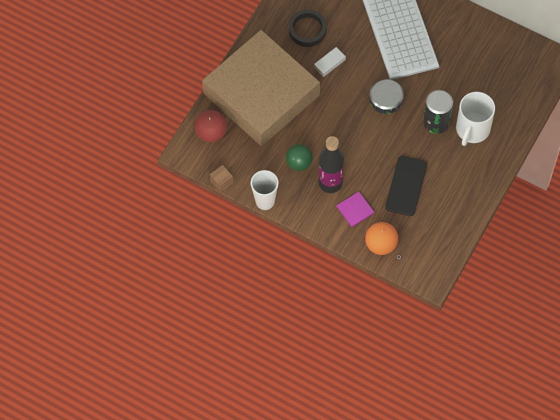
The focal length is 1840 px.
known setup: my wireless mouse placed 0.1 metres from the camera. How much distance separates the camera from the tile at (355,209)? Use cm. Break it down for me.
Actual size ≈ 6.7 cm
Edges: (344, 216), (366, 202)
Size in the image = √((366 − 344)² + (216 − 202)²) = 26 px
Depth = focal length × actual size ÷ size in the image = 1840 × 6.7 ÷ 26 = 474.2 cm
